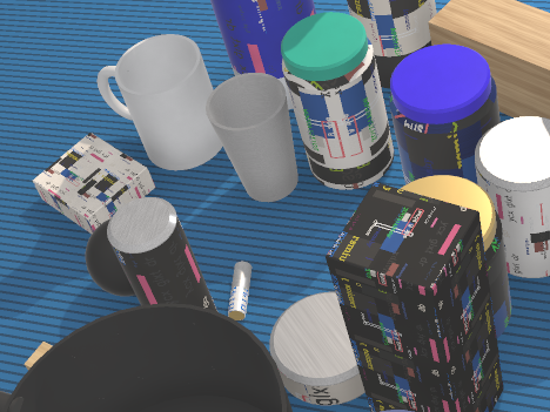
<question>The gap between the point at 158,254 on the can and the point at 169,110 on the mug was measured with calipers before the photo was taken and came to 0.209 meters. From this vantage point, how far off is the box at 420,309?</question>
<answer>The depth is 0.726 meters.</answer>
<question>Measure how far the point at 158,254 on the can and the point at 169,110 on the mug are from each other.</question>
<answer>According to the information above, 0.209 meters.</answer>
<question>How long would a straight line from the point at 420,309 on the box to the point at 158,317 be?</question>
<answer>0.217 meters</answer>
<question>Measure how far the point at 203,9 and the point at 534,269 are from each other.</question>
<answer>Straight line: 0.49 meters.</answer>
